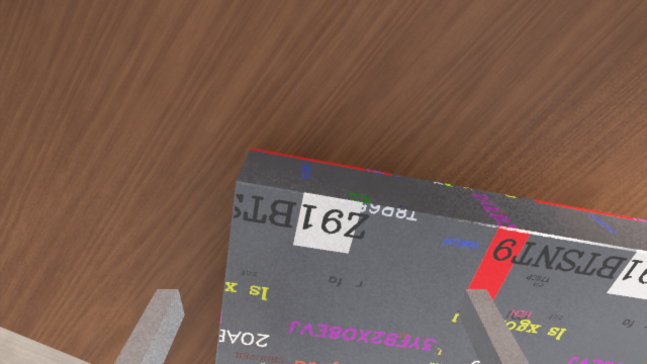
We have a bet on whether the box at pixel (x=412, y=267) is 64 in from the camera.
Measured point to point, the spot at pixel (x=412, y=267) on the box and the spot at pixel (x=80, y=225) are 7.3 in apart.
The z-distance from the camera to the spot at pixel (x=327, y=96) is 6.8 in.
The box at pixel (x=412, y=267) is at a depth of 6.7 in.
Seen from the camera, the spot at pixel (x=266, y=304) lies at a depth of 7 in.
